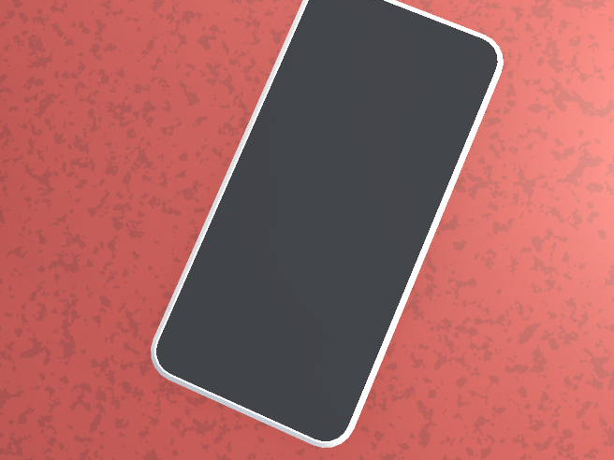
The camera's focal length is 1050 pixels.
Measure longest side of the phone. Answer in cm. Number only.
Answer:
14.3
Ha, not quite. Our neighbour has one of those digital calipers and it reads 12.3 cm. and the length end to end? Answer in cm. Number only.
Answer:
12.3
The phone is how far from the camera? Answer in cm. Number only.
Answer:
29.1
